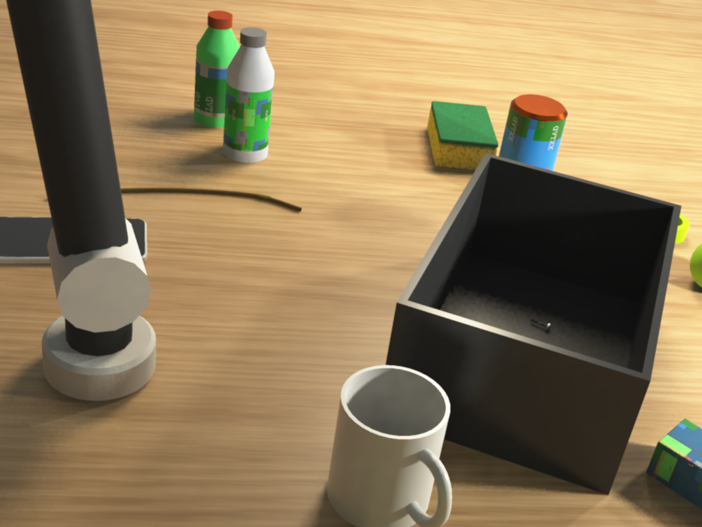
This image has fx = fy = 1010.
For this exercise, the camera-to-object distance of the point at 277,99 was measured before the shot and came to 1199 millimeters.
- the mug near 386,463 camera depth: 623 millimeters.
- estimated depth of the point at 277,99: 1199 millimeters.
